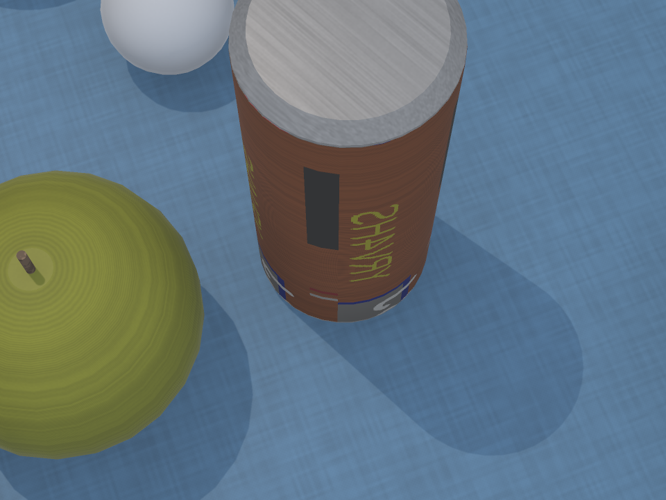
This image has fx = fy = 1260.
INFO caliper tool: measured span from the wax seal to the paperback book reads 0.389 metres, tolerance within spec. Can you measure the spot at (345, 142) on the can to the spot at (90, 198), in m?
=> 0.093
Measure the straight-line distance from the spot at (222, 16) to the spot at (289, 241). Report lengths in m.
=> 0.098
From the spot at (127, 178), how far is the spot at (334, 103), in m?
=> 0.156
